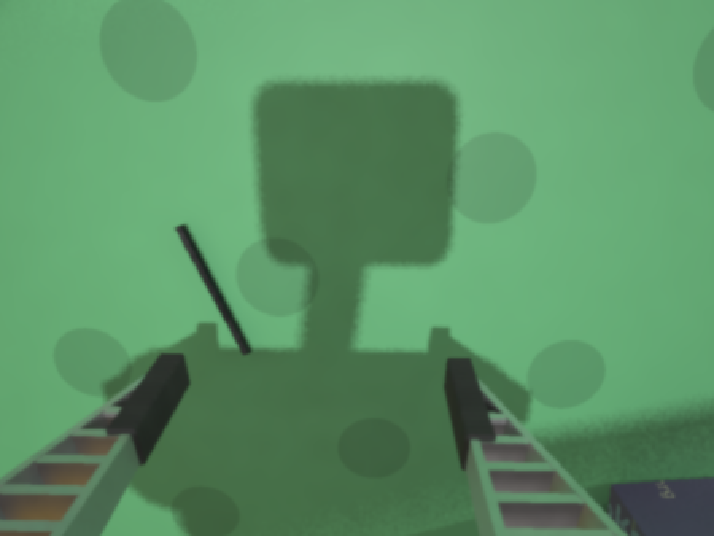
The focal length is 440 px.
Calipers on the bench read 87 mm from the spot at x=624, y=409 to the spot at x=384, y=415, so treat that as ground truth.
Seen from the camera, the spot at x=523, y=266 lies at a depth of 142 mm.
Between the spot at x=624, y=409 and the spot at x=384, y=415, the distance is 87 mm.
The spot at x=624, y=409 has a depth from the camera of 156 mm.
